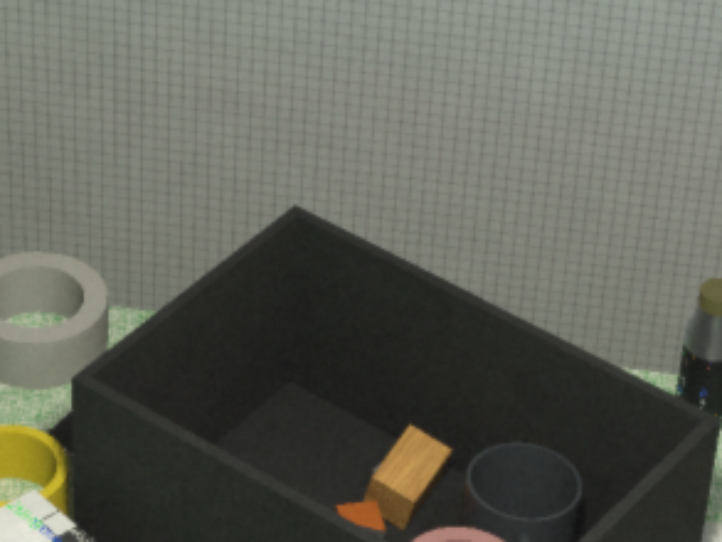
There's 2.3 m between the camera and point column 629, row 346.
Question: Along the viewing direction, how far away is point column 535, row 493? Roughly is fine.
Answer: ~1.9 m

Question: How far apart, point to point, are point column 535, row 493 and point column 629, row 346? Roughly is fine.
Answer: ~0.4 m

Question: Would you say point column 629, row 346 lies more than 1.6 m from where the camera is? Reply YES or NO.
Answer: YES

